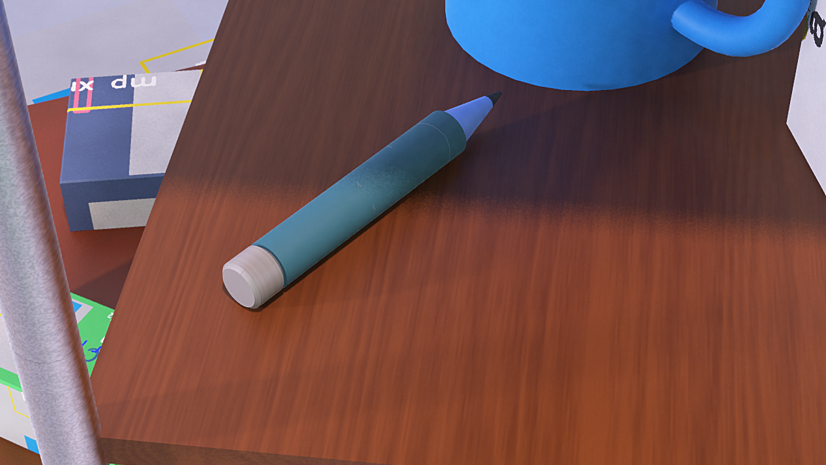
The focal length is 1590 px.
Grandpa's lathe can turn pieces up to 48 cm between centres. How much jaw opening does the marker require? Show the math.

Depth ≈ 37.7 cm
Edges: (350, 172), (381, 213)
Span in pixels = sqrt((381 - 350)^2 + (213 - 172)^2) = 51 px
Physical span = depth * span in pixels / focal length = 37.7 * 51 / 1590 = 1.2 cm
